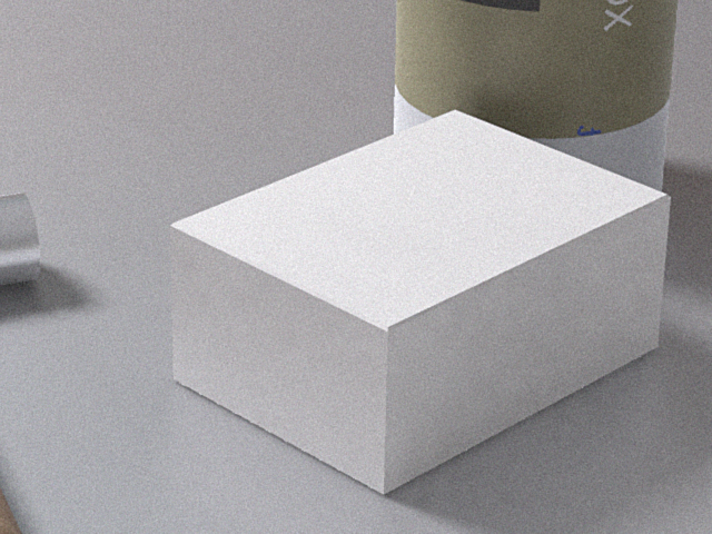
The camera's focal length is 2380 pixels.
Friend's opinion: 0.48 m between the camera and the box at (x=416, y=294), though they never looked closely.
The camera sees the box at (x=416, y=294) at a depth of 0.61 m.
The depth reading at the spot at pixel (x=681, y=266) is 0.74 m.
